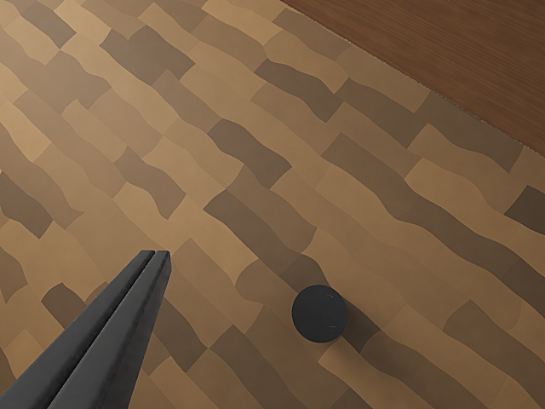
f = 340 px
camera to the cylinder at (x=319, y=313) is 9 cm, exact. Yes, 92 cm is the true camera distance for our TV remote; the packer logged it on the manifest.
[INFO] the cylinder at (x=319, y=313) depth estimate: 9 cm
